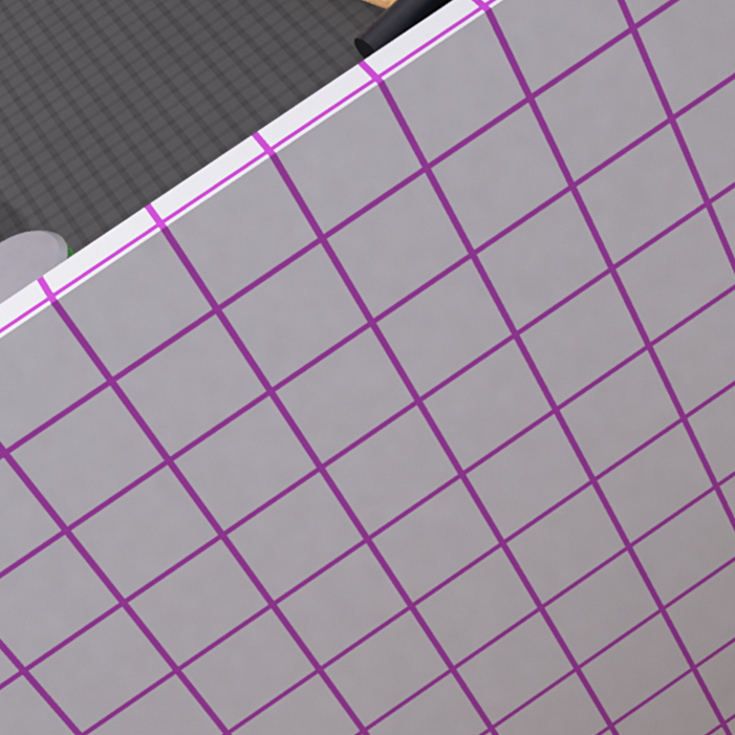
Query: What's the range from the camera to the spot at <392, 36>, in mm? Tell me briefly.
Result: Seen from the camera, the spot at <392, 36> lies at a depth of 1562 millimetres.
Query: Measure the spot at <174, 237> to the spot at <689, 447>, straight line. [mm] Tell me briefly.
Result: Measured point to point, the spot at <174, 237> and the spot at <689, 447> are 317 millimetres apart.
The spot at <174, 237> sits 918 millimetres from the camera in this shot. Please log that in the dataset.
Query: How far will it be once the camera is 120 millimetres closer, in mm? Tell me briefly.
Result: That comes to 798 millimetres.
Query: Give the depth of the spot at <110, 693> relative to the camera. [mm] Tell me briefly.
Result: The z-distance from the camera to the spot at <110, 693> is 1034 millimetres.
